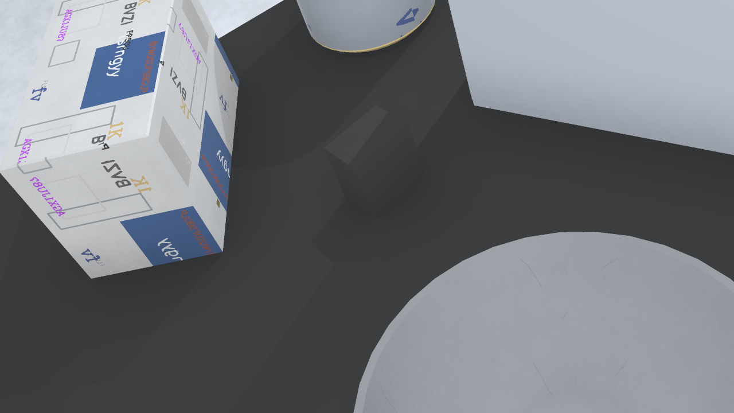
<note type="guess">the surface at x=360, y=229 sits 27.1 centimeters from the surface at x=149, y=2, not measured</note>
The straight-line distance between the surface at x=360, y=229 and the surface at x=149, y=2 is 14.6 centimeters.
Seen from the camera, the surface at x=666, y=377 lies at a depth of 29.8 centimeters.
